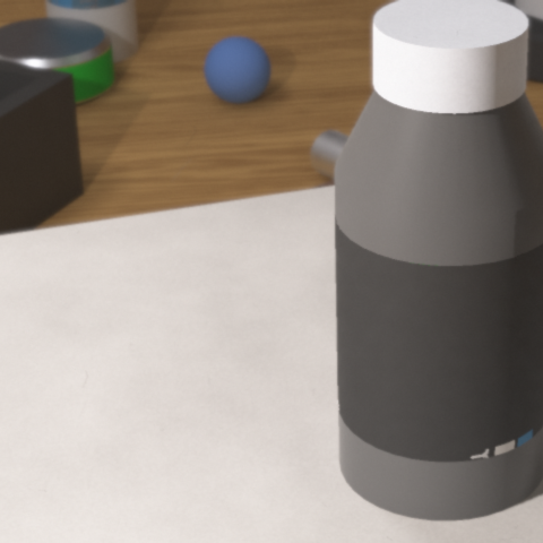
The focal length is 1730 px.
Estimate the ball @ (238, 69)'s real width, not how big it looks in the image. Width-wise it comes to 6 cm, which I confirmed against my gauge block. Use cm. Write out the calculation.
Real size = 6.0 cm, as given
So the width is 6.0 cm.
